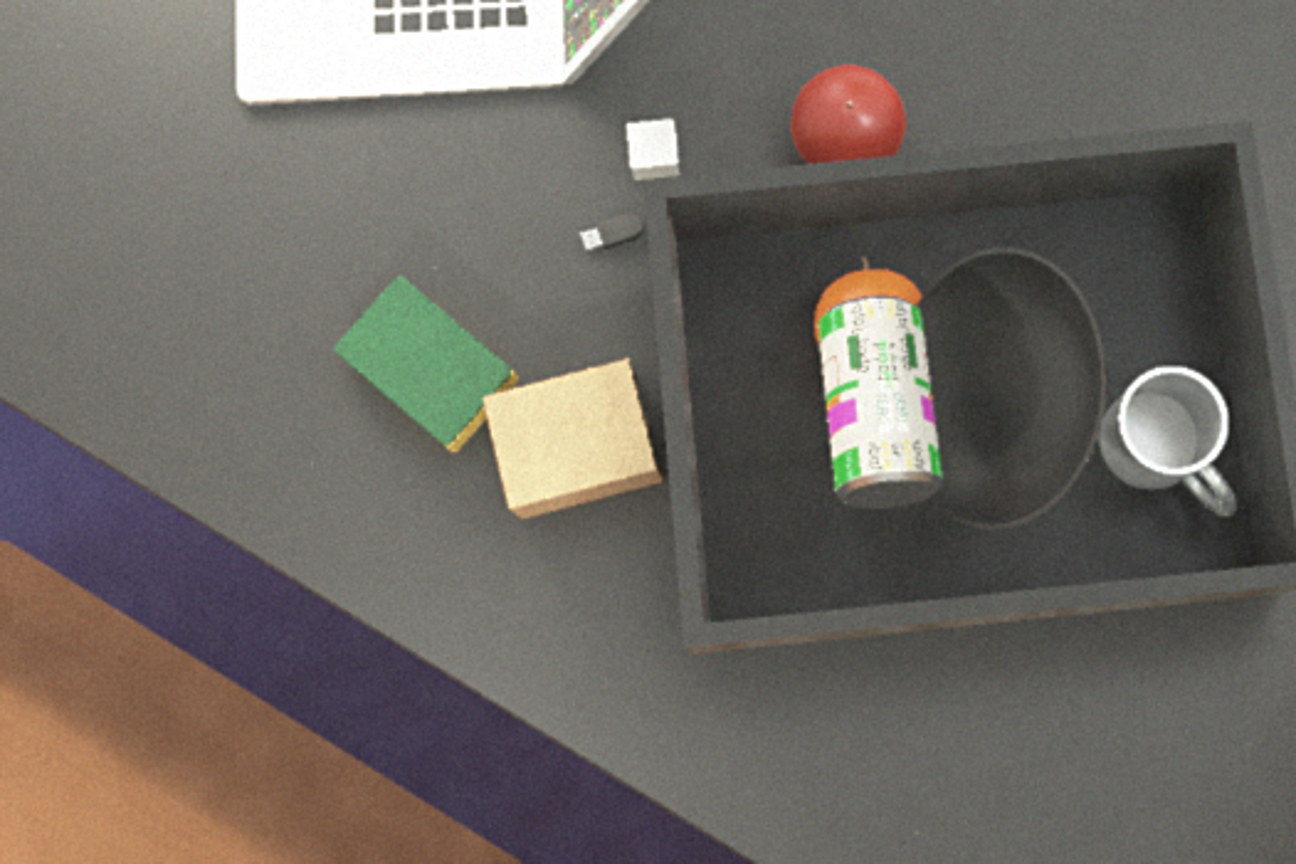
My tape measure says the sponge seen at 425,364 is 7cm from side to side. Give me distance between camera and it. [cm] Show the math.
Actual size ≈ 7.0 cm (as stated)
Edge pixels: (393, 402), (457, 326)
Size in the image = √((457 − 393)² + (402 − 326)²) = 99 px
Focal length ≈ 2000 px
Depth = focal length × actual size / size in the image = 2000 × 7.0 / 99 = 141.4 cm
